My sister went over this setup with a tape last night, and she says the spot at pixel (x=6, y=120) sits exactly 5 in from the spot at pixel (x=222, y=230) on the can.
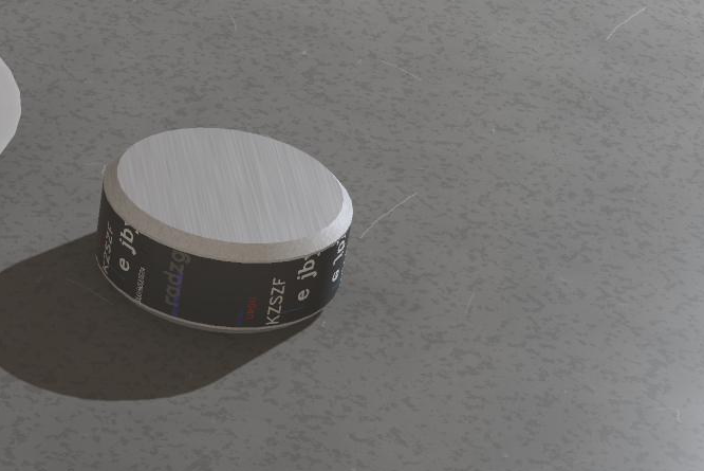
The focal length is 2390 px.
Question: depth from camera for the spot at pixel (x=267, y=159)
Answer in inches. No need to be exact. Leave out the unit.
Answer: 34

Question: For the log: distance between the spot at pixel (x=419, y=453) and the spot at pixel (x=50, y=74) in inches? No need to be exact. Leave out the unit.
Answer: 11

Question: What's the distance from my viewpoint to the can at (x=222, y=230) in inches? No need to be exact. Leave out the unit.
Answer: 32

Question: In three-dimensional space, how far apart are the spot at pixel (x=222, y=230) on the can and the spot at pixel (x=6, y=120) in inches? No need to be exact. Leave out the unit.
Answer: 5

